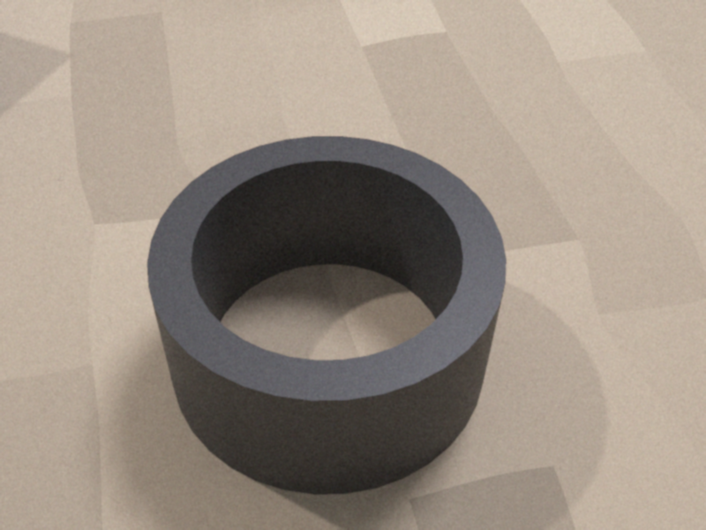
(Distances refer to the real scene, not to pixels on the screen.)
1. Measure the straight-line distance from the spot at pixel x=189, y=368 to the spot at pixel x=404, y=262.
approximately 0.09 meters
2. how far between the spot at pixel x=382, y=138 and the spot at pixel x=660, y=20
approximately 0.16 meters
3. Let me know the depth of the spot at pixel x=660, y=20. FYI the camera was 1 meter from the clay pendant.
approximately 0.41 meters
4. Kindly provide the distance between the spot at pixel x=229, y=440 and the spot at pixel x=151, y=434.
approximately 0.03 meters
